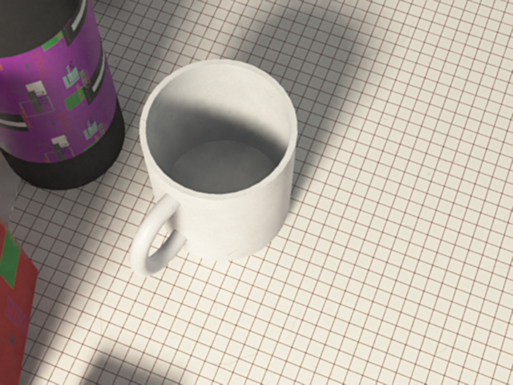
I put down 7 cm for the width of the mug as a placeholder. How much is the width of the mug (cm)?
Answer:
7.7 cm
